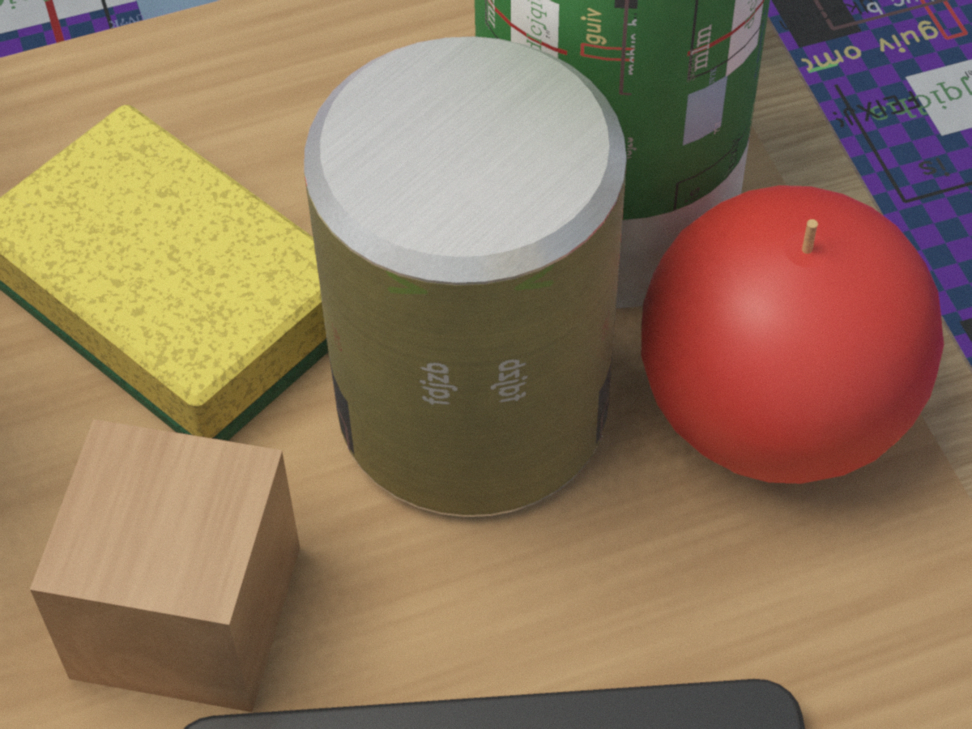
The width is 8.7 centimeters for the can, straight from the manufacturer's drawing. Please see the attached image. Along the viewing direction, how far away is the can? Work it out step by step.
Physical size = 8.7 cm (from the question)
Endpoints: (316, 265), (616, 287)
Apparent size = √((616 - 316)² + (287 - 265)²) = 301 px
Focal length ≈ 1950 px
Depth = focal length · physical size / apparent size = 1950 · 8.7 / 301 = 56.4 cm
